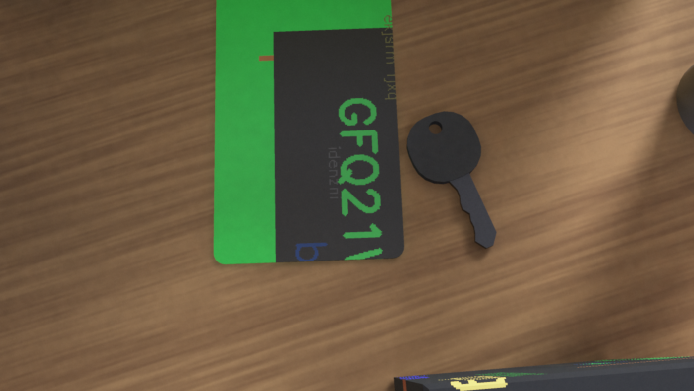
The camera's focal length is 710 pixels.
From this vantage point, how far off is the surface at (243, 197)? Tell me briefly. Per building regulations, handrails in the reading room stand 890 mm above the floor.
Close to 206 mm.

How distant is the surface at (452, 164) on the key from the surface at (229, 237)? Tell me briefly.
Estimated: 67 mm.

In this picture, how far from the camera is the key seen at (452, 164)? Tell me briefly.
It's about 205 mm away.

